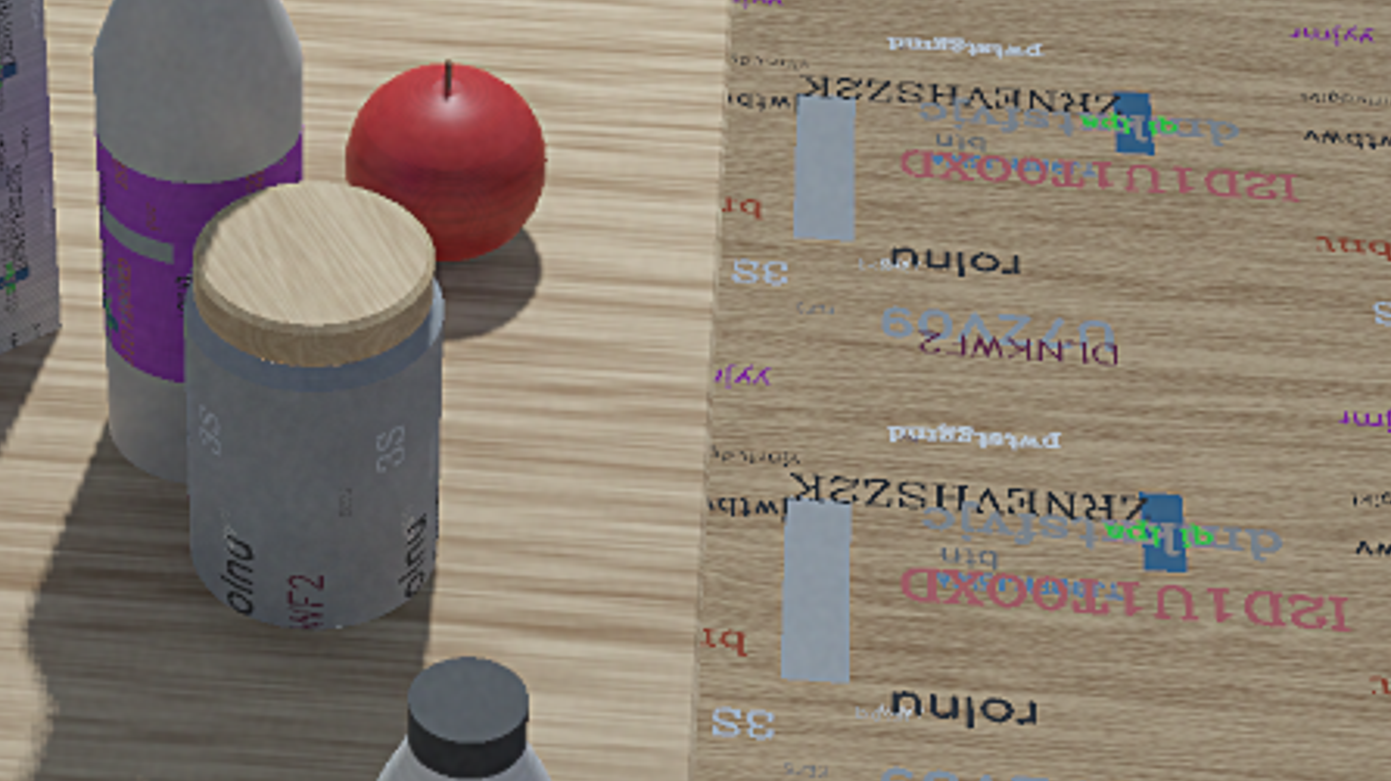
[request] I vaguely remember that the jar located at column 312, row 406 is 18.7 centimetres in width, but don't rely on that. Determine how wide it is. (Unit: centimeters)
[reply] 7.1
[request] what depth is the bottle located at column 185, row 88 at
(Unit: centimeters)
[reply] 114.7
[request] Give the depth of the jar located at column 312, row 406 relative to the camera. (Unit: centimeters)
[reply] 113
